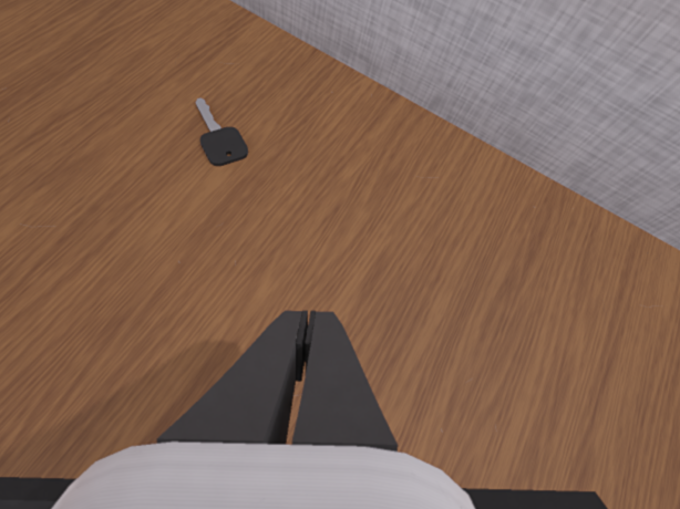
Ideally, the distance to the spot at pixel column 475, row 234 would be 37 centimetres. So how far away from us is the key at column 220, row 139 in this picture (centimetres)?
26.7 centimetres
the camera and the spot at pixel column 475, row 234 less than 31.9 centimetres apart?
yes
